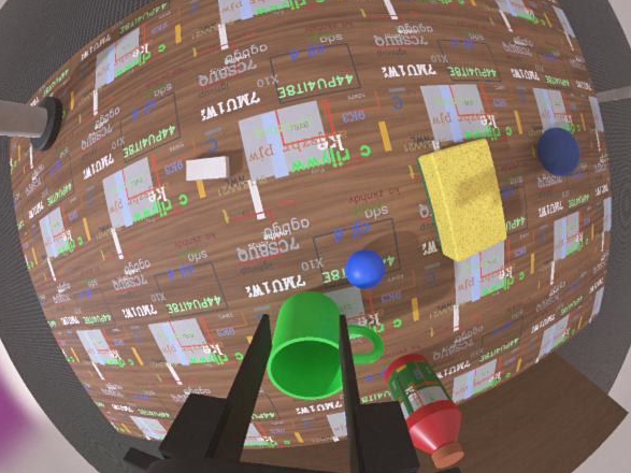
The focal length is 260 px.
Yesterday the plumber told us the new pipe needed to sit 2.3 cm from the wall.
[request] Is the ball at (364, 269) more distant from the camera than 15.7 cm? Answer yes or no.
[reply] yes
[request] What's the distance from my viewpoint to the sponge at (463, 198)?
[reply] approx. 22 cm
